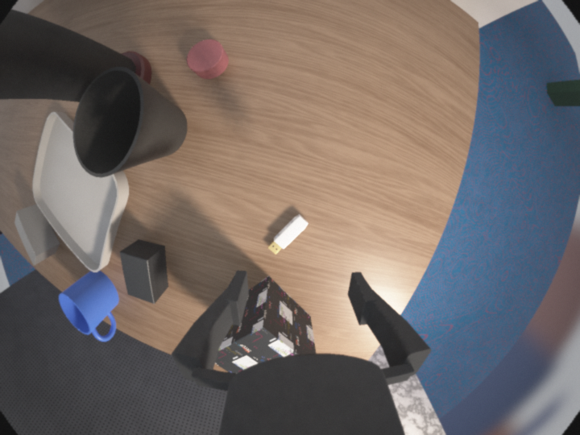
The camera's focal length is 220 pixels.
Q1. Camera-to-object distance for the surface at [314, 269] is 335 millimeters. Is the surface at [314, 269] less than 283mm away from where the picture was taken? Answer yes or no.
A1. No

